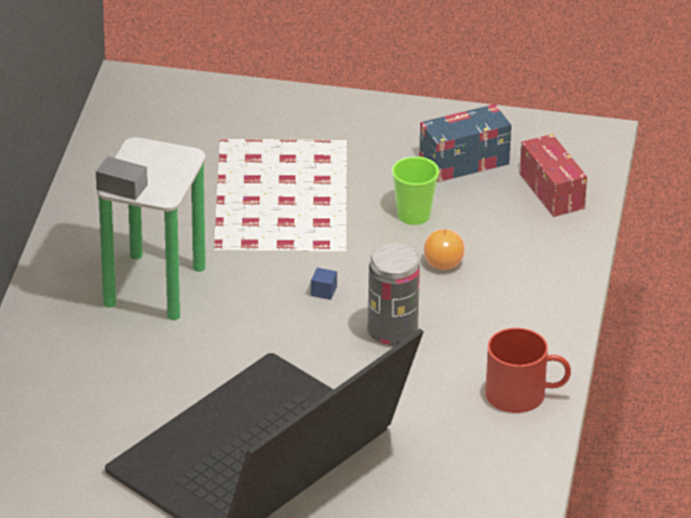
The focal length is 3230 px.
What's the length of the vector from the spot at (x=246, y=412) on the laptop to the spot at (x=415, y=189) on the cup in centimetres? 54 centimetres
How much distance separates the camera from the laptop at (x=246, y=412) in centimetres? 481 centimetres
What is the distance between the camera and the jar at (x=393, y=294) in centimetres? 489 centimetres
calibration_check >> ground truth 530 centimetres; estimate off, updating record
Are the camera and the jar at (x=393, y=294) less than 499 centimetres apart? No
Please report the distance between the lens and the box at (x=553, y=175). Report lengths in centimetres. 563 centimetres
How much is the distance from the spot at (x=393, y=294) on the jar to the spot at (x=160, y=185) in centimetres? 42 centimetres
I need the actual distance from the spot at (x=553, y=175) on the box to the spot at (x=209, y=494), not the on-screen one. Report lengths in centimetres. 96 centimetres
